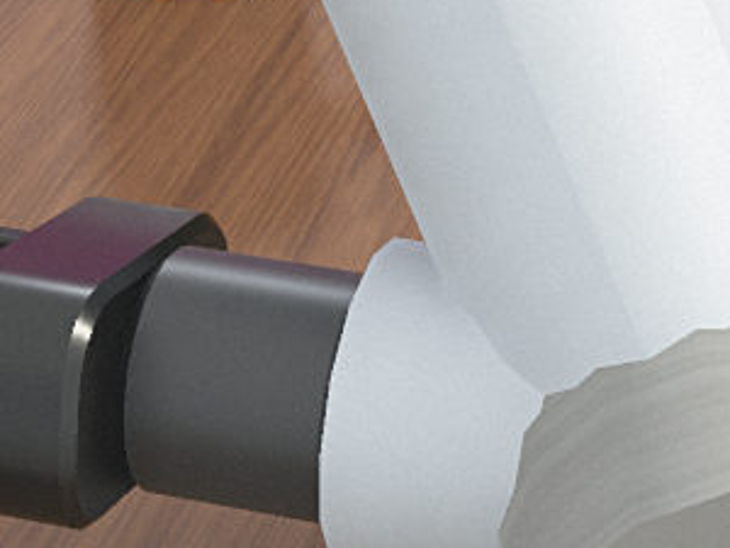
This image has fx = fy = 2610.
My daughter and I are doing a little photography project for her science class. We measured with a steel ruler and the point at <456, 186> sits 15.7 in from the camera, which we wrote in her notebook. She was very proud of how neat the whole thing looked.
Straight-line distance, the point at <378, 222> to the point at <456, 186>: 10.3 in.
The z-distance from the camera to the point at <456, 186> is 15.7 in.
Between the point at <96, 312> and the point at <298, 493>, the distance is 1.7 in.
